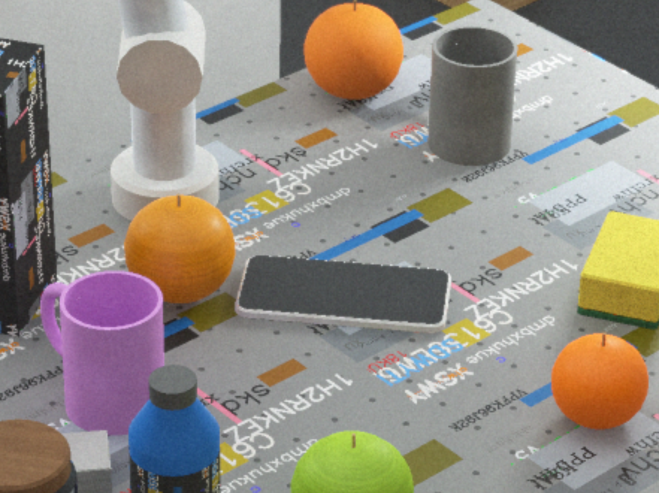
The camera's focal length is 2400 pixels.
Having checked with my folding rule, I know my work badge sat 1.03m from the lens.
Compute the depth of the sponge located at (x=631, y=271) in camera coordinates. about 1.77m
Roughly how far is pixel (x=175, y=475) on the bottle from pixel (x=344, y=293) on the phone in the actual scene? about 0.33m
